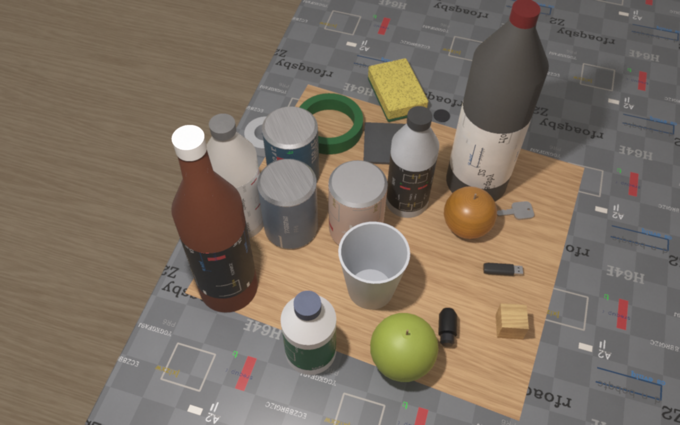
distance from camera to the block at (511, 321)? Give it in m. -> Estimated at 0.839 m.
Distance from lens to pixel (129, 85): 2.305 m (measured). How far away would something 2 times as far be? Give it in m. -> That would be 4.61 m.
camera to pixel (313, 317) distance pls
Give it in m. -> It's 0.799 m away.
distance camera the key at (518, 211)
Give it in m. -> The camera is 1.041 m from the key at (518, 211).
